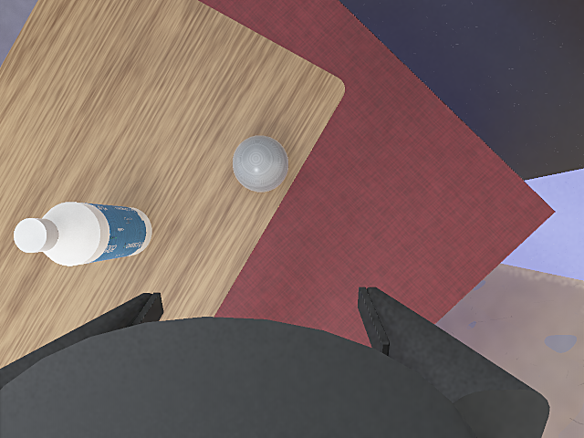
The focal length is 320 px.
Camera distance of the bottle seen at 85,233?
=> 0.312 m
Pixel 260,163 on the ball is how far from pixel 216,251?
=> 0.139 m
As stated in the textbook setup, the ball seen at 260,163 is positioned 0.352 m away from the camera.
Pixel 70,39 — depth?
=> 0.437 m
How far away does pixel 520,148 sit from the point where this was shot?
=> 0.522 m
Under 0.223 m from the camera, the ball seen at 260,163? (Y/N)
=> N
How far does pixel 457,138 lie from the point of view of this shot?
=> 0.406 m
